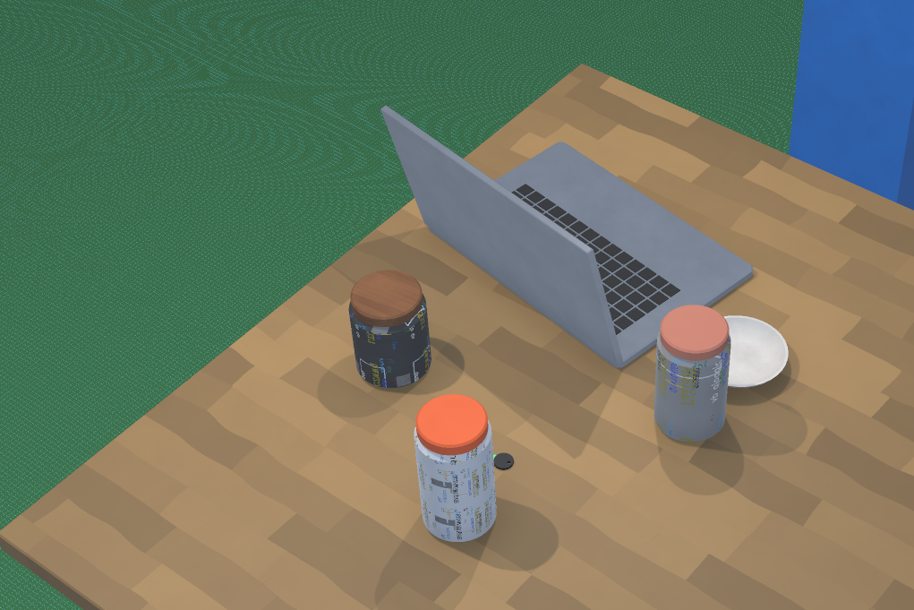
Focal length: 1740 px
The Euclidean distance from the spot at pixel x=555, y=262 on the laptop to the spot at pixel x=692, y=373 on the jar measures 0.2 m.
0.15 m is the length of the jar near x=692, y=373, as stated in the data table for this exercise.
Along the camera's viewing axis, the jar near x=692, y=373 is 1.77 m out.
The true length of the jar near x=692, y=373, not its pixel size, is 0.15 m.
